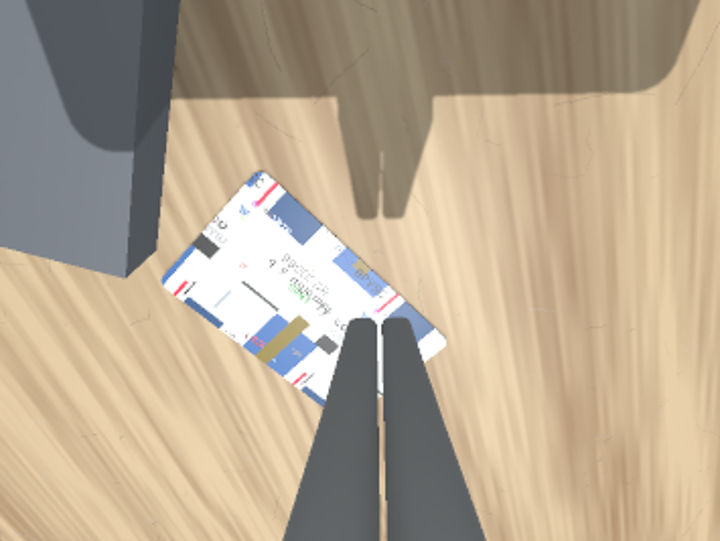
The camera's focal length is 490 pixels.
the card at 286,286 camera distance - 16.3 cm
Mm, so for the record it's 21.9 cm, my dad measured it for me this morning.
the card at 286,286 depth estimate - 21.9 cm
